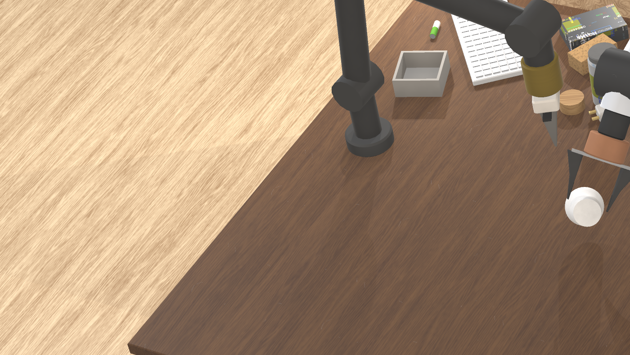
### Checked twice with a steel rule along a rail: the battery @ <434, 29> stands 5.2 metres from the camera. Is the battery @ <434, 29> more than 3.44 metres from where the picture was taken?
yes

